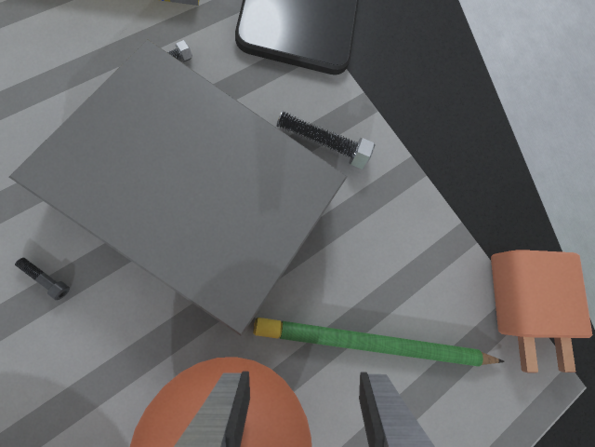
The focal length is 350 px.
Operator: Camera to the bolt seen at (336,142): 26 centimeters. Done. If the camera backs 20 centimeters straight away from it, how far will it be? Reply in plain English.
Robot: It works out to 46 centimeters.
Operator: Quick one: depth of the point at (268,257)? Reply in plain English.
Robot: Depth: 20.4 centimeters.
